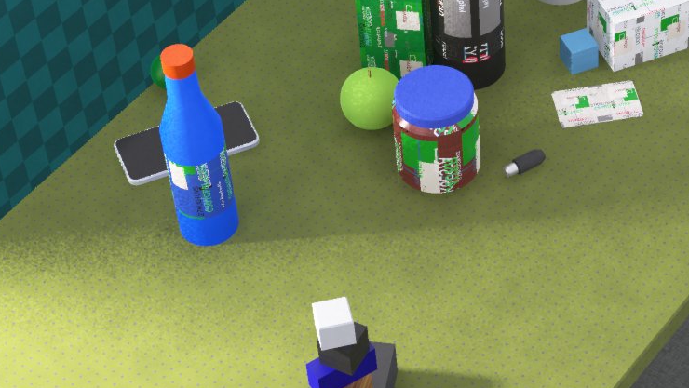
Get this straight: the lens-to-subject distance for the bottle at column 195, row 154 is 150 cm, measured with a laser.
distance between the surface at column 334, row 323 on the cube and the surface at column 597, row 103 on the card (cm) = 43
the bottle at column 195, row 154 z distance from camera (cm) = 150
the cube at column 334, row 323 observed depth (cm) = 132
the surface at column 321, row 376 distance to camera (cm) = 135
